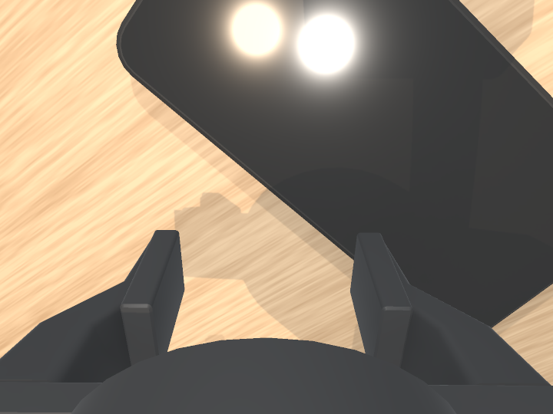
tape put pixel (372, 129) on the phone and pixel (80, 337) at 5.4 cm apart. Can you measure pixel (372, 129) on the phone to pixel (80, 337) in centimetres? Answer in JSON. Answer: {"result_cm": 5.4}
